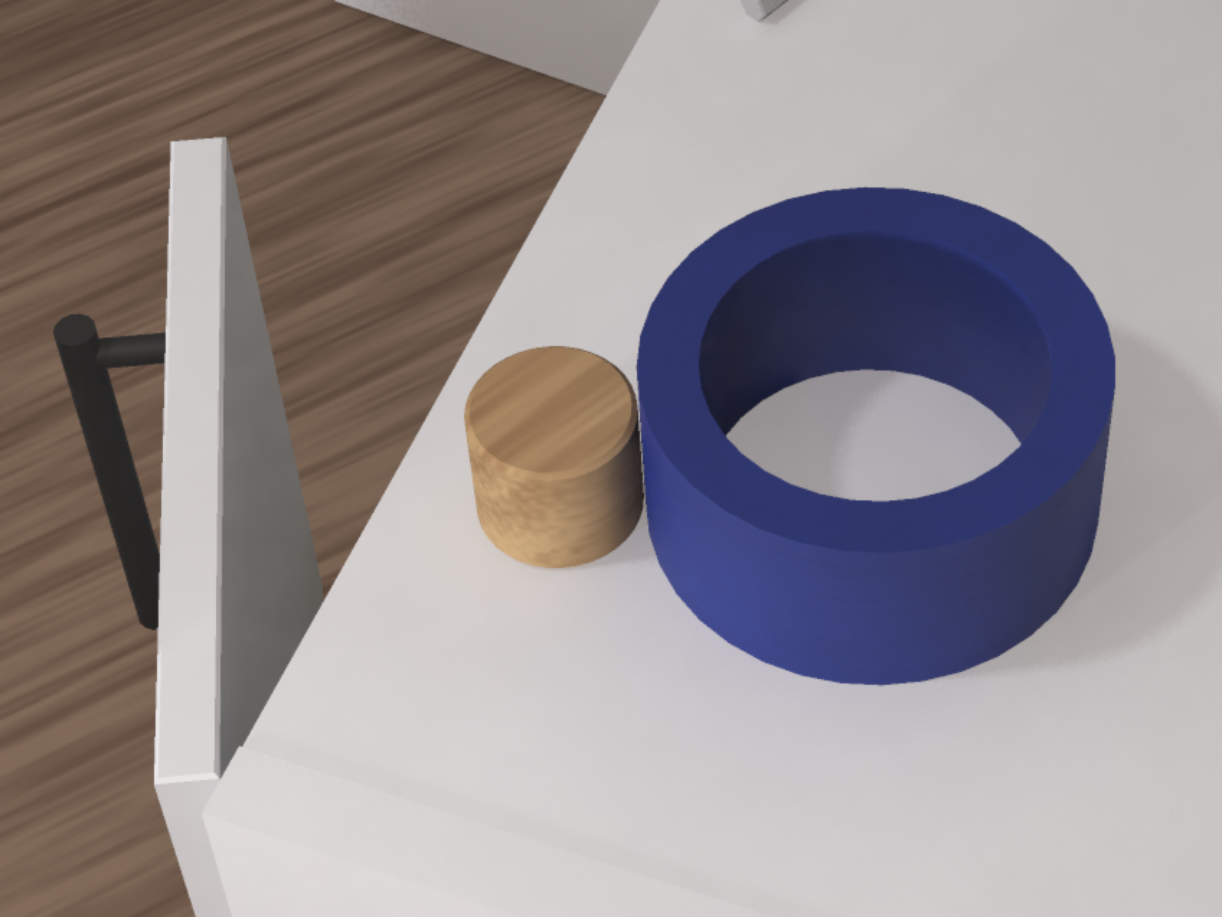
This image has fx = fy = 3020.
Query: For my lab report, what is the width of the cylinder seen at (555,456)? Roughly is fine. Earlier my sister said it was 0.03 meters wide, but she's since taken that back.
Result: 0.04 meters
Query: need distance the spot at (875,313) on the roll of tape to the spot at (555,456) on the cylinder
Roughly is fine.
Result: 0.09 meters
